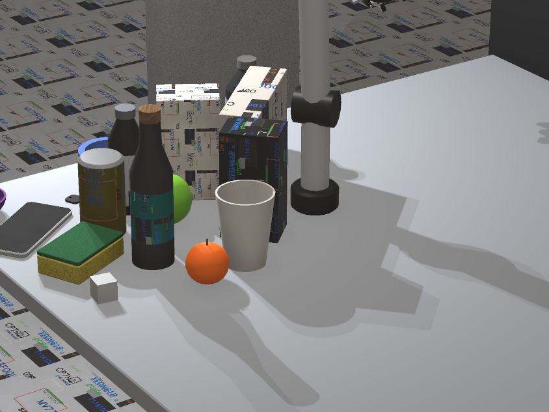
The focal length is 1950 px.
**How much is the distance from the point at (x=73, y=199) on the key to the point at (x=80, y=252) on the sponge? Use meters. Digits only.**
0.24

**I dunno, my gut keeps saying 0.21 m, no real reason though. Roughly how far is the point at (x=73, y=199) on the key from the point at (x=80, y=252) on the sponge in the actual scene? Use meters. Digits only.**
0.24

